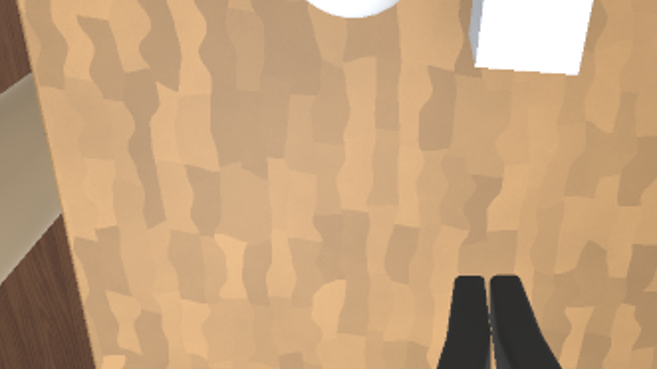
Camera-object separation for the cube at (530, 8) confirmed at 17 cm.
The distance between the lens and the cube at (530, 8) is 17 cm.
